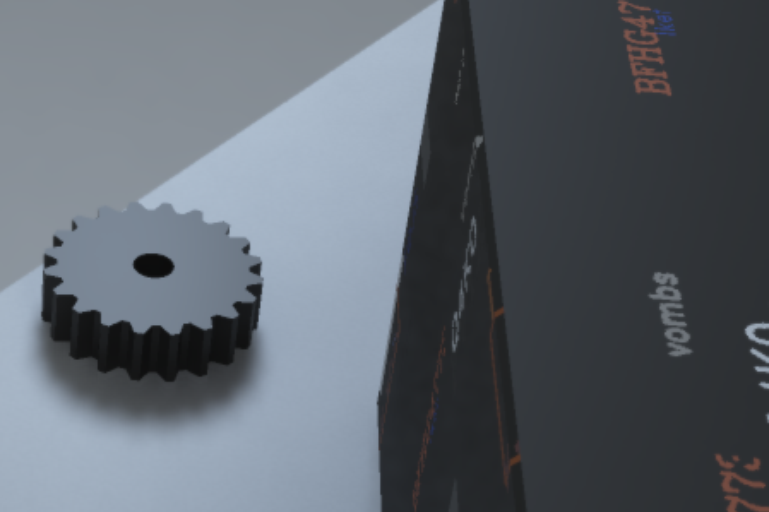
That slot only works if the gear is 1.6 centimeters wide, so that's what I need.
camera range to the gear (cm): 34.6
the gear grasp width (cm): 3.3
